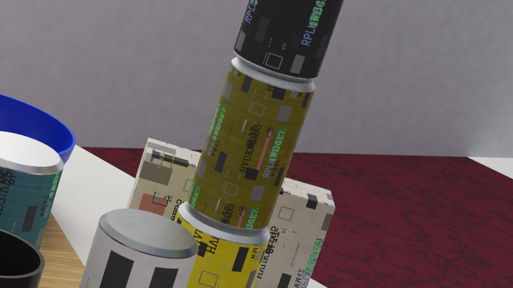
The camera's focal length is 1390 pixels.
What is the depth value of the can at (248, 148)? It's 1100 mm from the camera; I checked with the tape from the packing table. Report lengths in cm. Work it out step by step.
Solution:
Distance = 110.0 cm, as given
No estimate is needed, so the answer is 110.0 cm.
